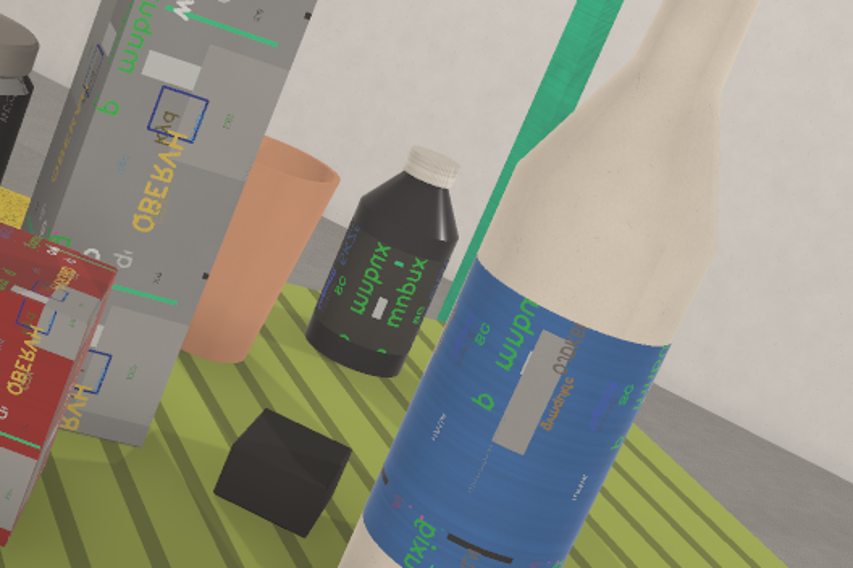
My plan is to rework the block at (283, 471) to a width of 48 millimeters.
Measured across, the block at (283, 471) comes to 46 millimeters.
